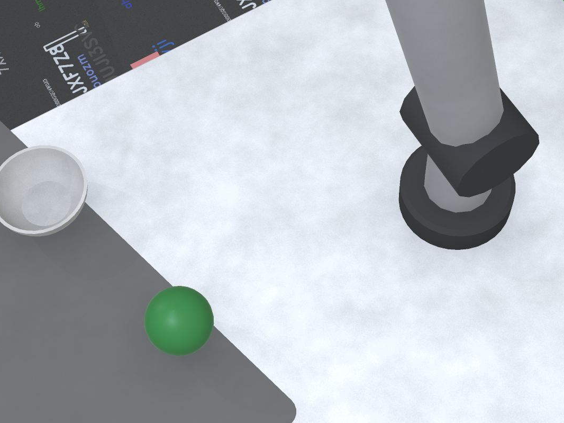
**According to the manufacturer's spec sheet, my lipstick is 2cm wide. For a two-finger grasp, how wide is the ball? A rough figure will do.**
around 6cm

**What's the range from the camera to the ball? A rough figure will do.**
around 85cm

